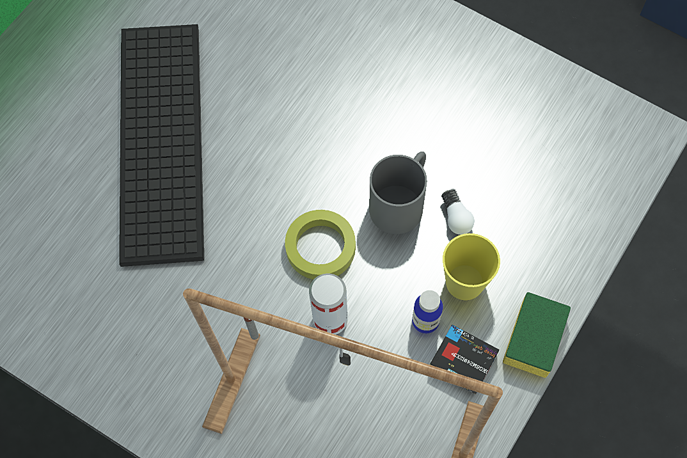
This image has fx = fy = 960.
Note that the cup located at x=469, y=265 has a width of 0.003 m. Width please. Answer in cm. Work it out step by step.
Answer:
0.003 m can't be right, so I'll go by the picture.
Distance ≈ 144.4 cm
Endpoints: (443, 266), (499, 266)
Size in the image = 499 - 443 = 56 px
Physical size = distance * size in the image / focal length = 144.4 * 56 / 960 = 8.4 cm
